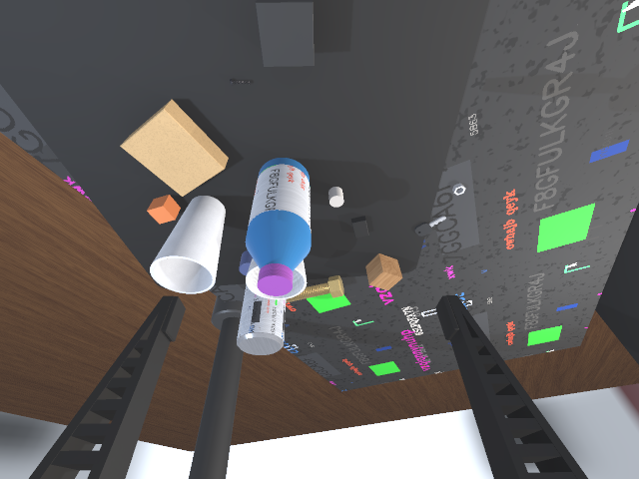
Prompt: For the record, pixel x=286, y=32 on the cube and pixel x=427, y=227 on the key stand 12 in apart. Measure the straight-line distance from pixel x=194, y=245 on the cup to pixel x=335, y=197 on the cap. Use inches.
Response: 6.7

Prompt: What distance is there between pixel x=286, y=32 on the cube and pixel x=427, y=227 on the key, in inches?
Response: 12

